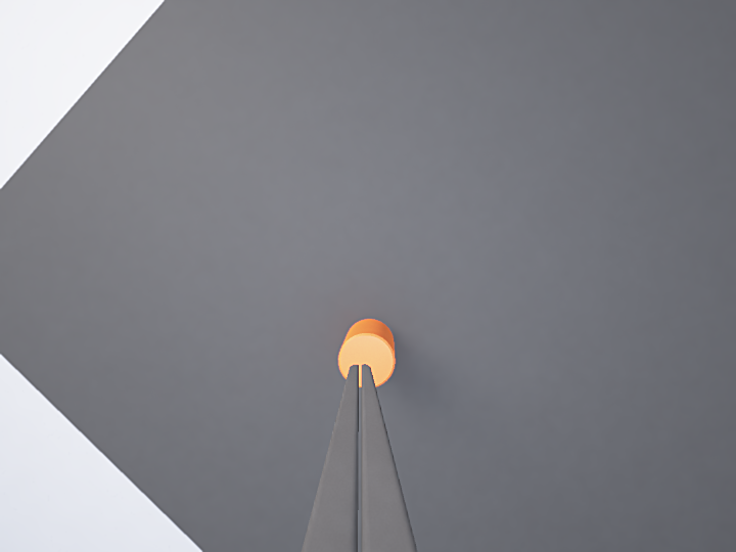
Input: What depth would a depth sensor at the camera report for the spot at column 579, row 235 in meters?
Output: 0.26
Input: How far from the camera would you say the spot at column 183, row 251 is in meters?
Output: 0.275
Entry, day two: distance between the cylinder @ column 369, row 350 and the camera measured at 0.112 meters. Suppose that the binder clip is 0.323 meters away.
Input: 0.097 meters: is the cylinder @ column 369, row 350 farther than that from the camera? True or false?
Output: True
